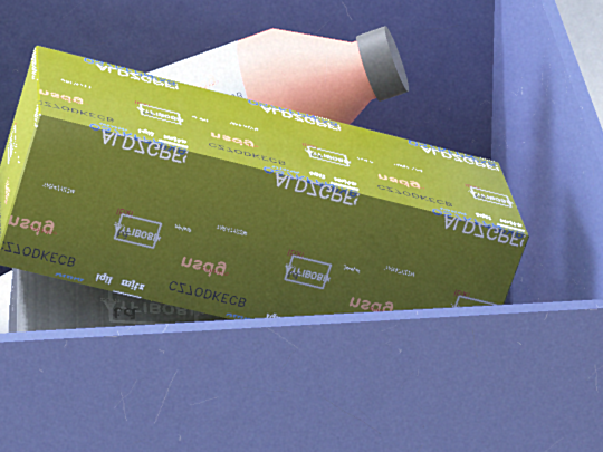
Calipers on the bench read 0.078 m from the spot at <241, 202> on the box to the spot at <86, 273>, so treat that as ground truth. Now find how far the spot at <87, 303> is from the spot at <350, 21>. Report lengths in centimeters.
34 centimetres
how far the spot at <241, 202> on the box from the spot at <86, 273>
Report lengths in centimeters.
7.8 centimetres
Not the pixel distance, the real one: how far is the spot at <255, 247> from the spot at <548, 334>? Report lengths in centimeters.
16.7 centimetres
